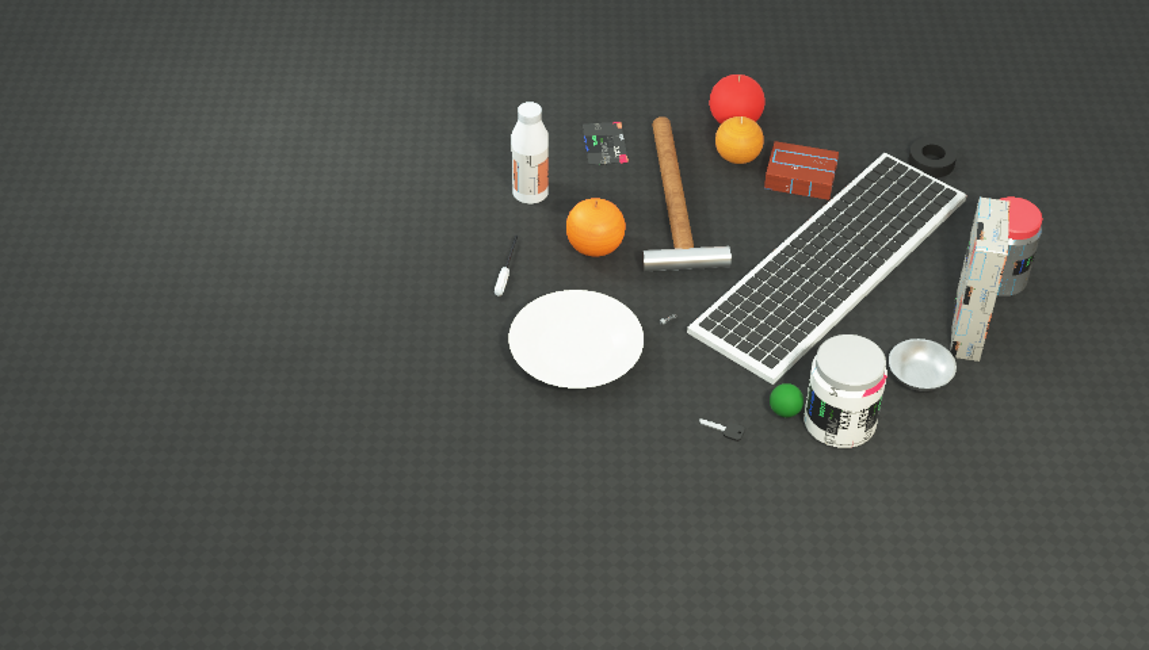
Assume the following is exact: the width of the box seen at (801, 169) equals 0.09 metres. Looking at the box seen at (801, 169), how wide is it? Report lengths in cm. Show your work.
Physical size = 9.0 cm (given)
So the width is 9.0 cm.
